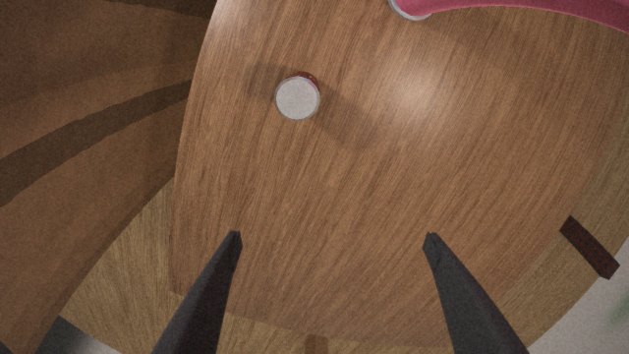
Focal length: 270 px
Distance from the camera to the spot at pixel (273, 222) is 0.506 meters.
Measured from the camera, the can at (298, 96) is 0.301 meters away.
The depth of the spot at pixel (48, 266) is 0.352 meters.
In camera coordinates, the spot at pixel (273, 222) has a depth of 0.506 meters.
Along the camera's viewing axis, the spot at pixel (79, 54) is 0.314 meters out.
